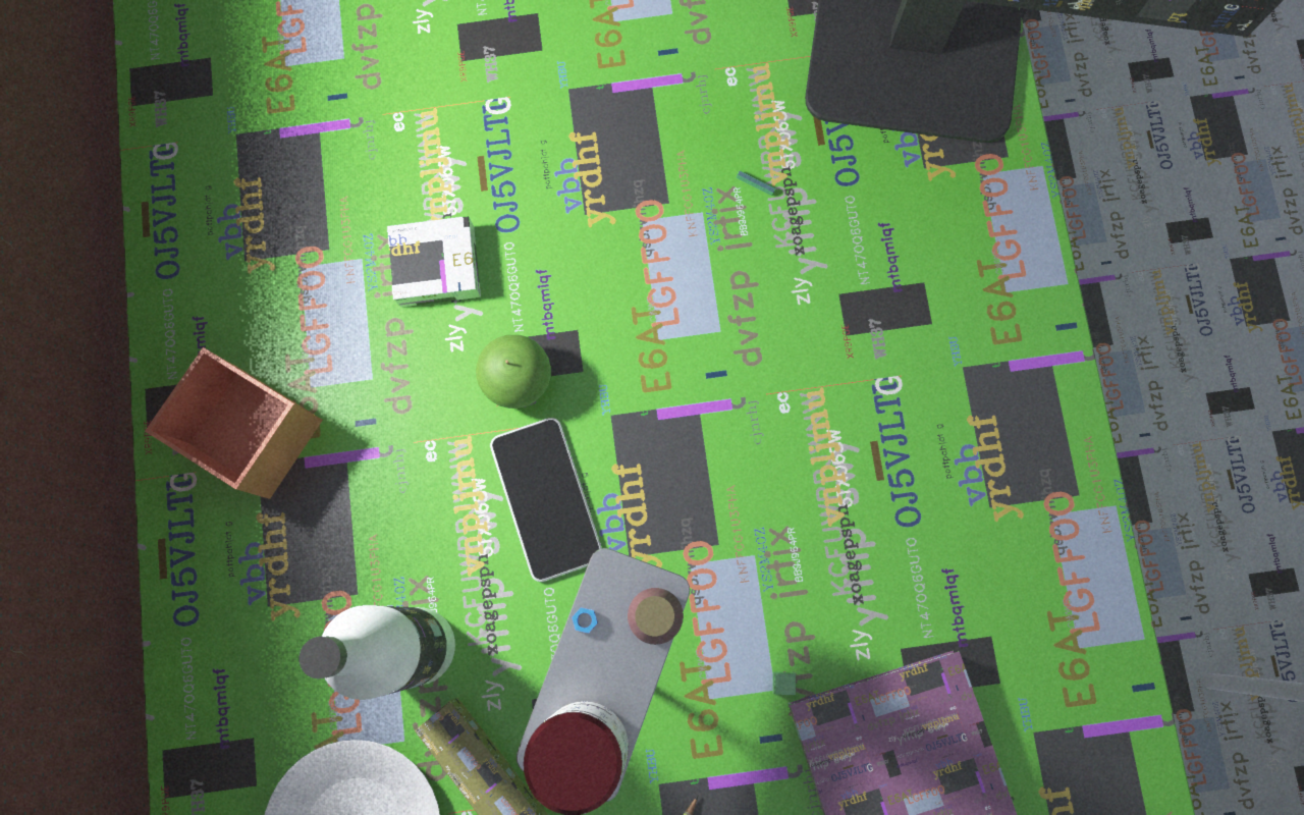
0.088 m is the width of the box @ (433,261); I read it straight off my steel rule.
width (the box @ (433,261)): 0.088 m.
